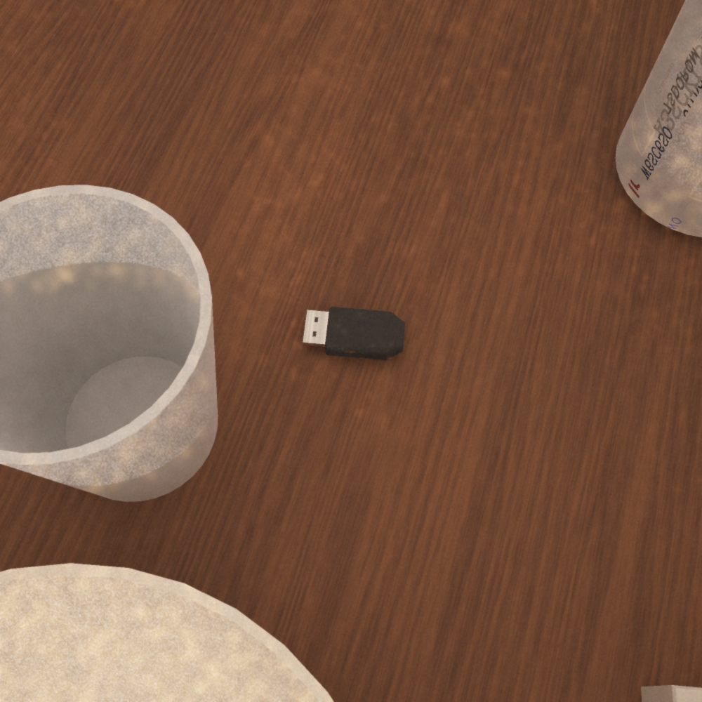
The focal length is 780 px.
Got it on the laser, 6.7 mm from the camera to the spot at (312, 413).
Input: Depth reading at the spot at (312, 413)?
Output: About 296 mm, going by the photo. Is 6.7 mm a typo?
